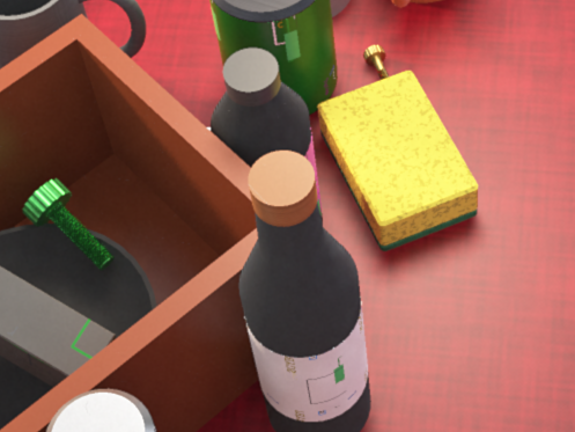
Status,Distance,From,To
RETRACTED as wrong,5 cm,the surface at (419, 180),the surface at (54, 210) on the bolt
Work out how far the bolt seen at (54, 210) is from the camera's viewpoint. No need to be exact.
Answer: 89 cm
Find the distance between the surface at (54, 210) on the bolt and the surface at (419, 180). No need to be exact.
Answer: 22 cm
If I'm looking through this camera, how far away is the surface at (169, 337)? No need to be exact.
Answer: 76 cm
